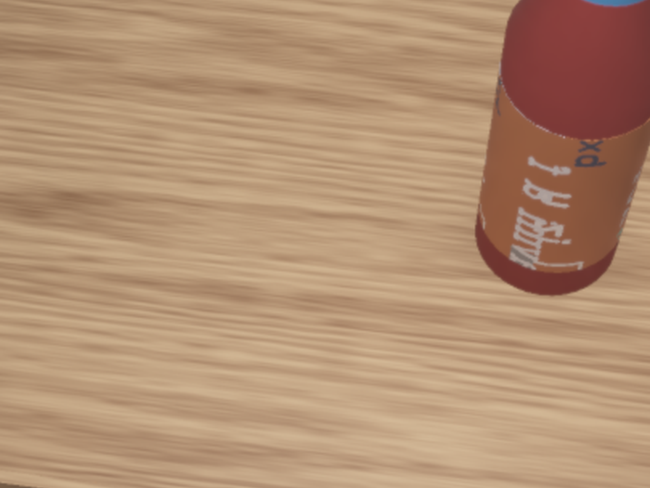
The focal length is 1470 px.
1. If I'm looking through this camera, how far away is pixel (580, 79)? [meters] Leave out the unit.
0.387
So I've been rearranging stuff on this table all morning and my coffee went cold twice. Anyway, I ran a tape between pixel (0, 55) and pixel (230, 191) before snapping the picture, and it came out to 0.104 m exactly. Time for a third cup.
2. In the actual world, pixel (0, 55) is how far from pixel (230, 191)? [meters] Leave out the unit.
0.104
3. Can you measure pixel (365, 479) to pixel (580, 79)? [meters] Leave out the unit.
0.139
